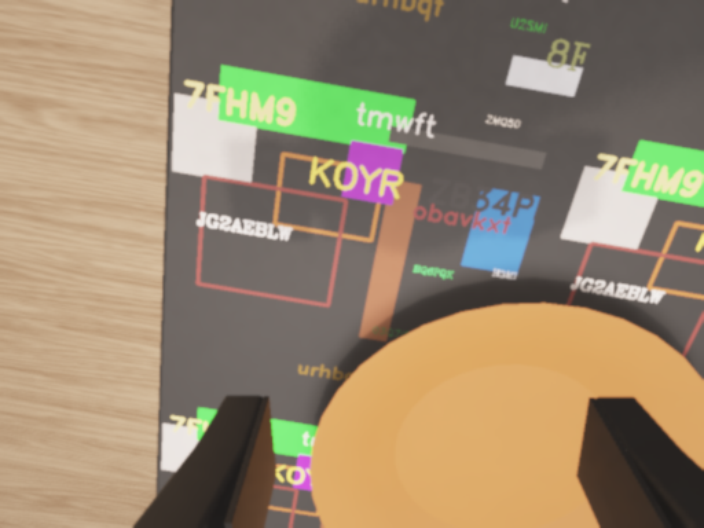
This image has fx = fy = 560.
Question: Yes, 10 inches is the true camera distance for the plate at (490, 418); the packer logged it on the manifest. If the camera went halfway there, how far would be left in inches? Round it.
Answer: 5 inches

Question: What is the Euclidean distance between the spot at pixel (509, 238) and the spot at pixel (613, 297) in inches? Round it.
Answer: 2 inches

